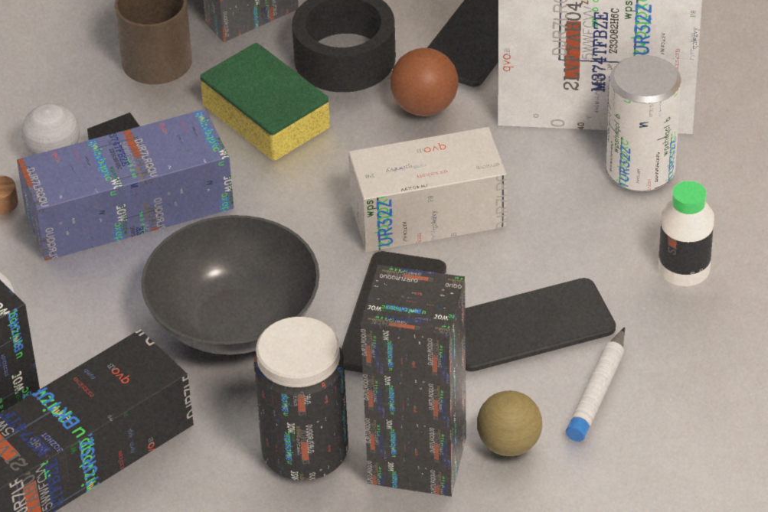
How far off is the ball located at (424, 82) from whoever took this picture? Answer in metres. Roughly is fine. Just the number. 2.7
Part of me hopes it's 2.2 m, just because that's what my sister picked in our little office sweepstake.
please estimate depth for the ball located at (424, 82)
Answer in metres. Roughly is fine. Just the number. 2.7
